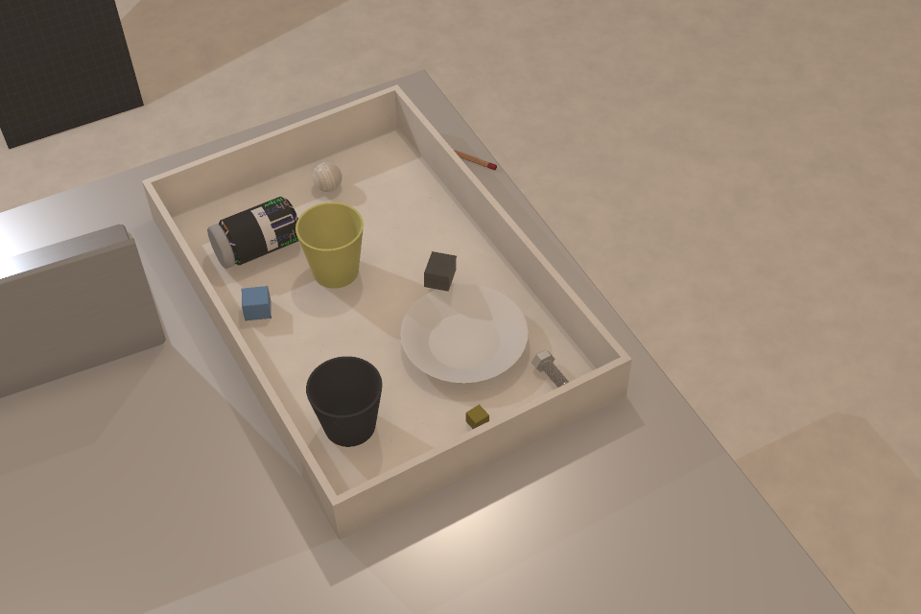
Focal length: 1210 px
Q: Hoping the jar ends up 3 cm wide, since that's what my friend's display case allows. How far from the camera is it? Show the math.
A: Real size ≈ 6.3 cm
Edge pixels: (246, 210), (263, 254)
Size in pixels = sqrt((263 - 246)^2 + (254 - 210)^2) = 47 px
Depth = focal length * real size / size in pixels = 1210 * 6.3 / 47 = 162.2 cm
